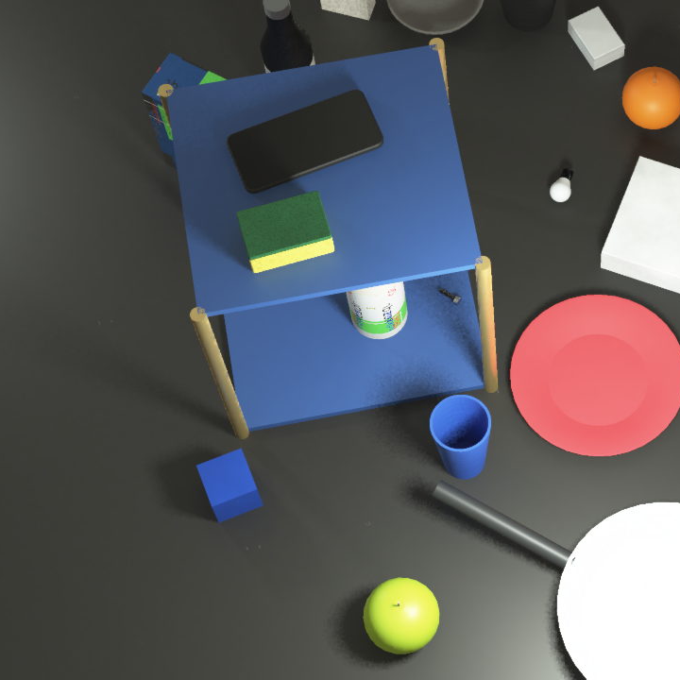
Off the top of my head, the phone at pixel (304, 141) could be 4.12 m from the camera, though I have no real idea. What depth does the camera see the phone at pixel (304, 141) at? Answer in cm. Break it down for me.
Actual size ~ 15.2 cm
Edge pixels: (236, 166), (373, 116)
Apparent size = sqrt((373 - 236)**2 + (166 - 116)**2) = 146 px
Focal length ~ 2020 px
Depth = focal length * actual size / apparent size = 2020 * 15.2 / 146 = 210.3 cm
